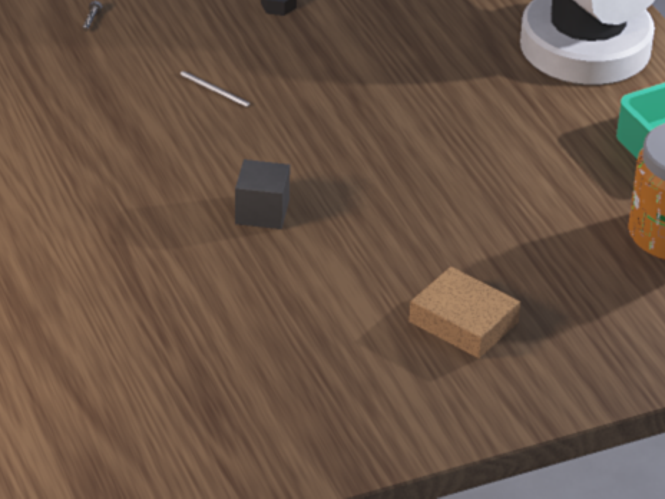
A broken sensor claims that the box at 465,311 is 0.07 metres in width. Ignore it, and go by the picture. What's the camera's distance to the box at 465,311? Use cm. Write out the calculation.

Real span ~ 7.8 cm
Endpoints: (423, 290), (505, 333)
Apparent span = sqrt((505 - 423)**2 + (333 - 290)**2) = 93 px
Focal length ~ 2320 px
Depth = focal length * real span / apparent span = 2320 * 7.8 / 93 = 194.6 cm
